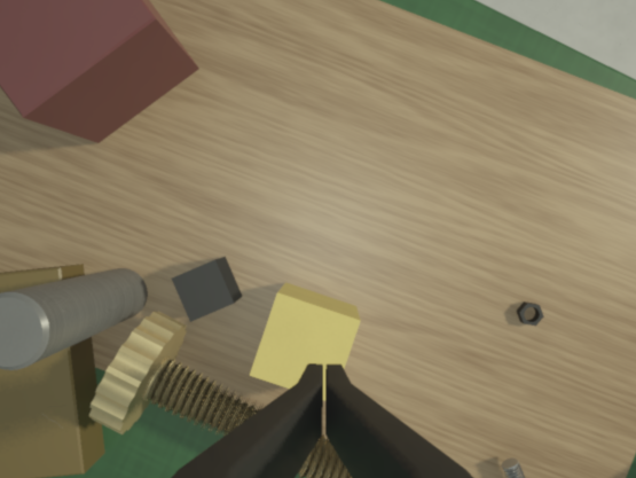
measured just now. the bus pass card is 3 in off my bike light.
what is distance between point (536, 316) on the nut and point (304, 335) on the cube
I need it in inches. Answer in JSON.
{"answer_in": 4.3}

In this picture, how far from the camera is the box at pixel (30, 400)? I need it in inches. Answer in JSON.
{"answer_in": 8.5}

